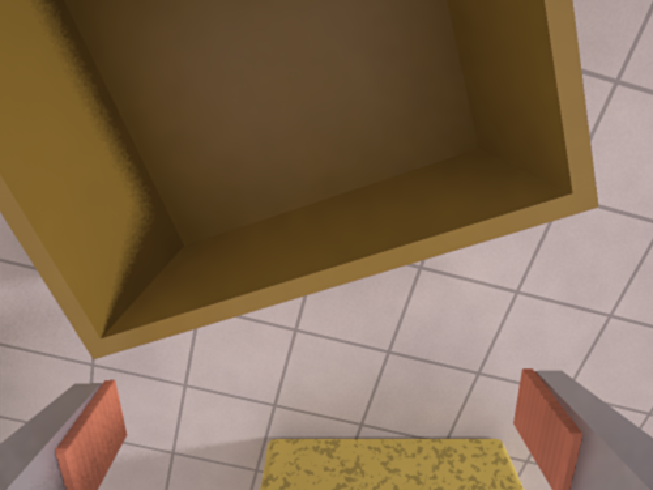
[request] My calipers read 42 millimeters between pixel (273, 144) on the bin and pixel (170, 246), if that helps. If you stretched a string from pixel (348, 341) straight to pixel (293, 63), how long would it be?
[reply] About 90 millimeters.
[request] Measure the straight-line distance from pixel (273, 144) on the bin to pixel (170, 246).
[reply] 42 millimeters.
